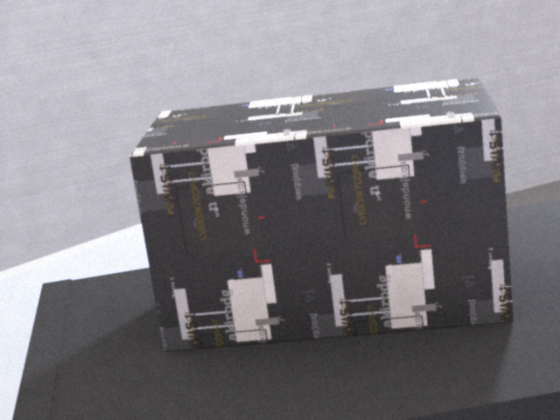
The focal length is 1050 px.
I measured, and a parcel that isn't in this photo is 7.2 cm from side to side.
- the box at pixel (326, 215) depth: 36 cm
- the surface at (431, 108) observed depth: 36.6 cm
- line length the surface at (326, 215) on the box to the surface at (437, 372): 6.4 cm
